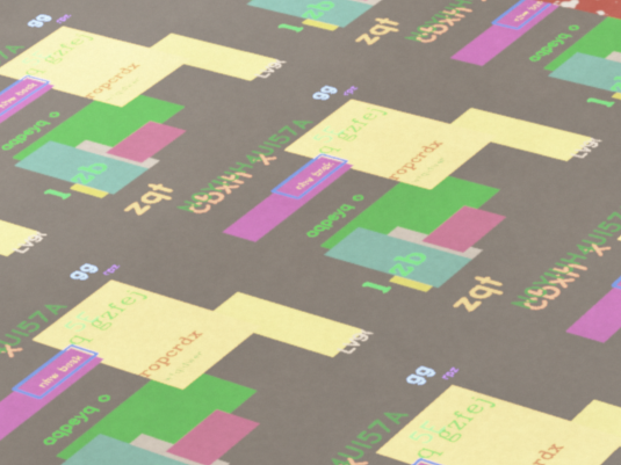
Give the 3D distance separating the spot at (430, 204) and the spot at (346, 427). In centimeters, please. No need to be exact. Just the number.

5

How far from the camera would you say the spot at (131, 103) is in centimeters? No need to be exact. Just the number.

45

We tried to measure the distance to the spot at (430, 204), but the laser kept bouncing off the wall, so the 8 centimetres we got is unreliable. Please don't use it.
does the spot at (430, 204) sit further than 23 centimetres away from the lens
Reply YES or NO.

YES

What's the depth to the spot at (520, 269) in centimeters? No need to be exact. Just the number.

40

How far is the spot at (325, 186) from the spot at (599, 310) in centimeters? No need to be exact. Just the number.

5

